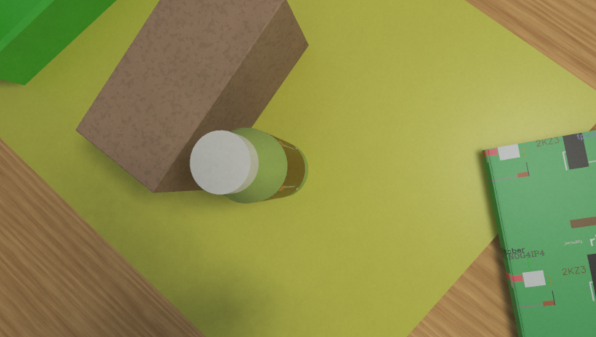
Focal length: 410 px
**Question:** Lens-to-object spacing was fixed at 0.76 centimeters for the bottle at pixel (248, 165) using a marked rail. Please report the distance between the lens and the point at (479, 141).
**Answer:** Close to 28.7 centimeters.

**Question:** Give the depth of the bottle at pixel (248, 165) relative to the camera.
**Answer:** Roughly 18.8 centimeters. The 0.76 centimeters figure must have the wrong number or unit.

